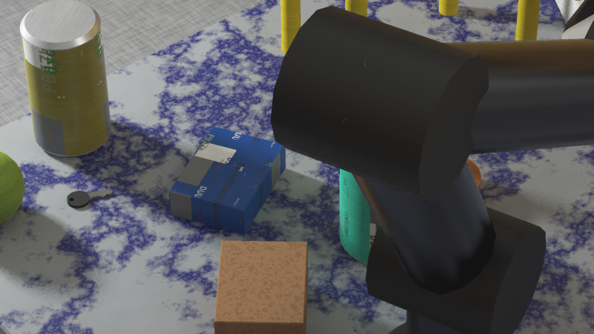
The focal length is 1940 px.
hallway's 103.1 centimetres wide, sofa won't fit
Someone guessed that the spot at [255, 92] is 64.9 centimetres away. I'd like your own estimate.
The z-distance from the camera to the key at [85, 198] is 159.2 centimetres.
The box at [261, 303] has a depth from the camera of 143.9 centimetres.
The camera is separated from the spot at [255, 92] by 169.6 centimetres.
